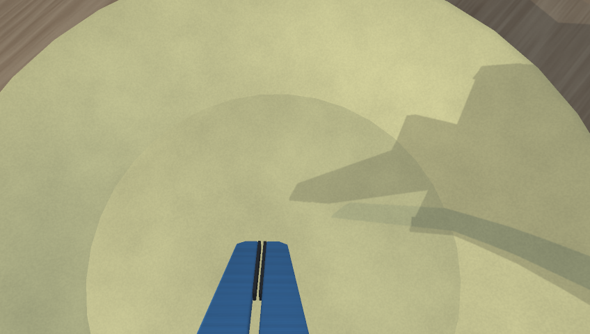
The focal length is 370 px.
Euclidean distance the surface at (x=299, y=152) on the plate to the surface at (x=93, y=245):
9.4 cm
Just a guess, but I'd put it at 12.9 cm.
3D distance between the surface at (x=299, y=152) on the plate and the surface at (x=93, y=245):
9.4 cm
